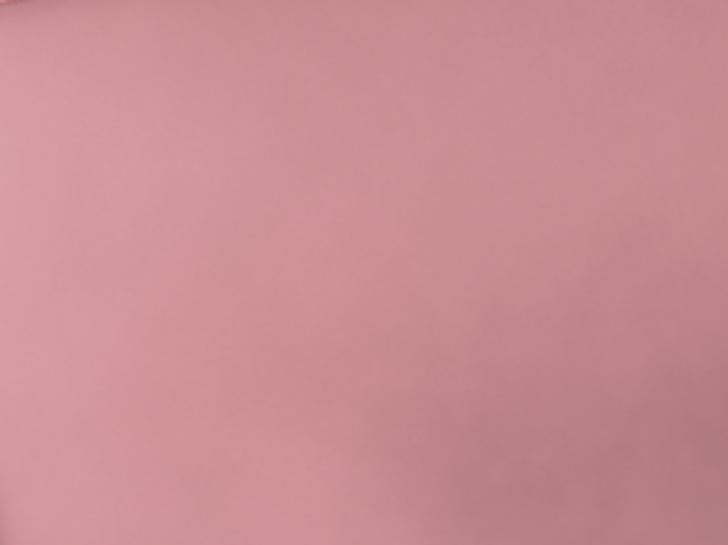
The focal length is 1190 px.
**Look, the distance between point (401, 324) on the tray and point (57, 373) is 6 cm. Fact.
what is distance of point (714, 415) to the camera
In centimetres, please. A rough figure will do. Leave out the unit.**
21

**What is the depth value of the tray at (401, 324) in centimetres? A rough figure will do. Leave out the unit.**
20

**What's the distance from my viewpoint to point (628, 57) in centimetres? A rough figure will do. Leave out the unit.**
19

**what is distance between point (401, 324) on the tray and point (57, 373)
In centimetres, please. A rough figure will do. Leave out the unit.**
6

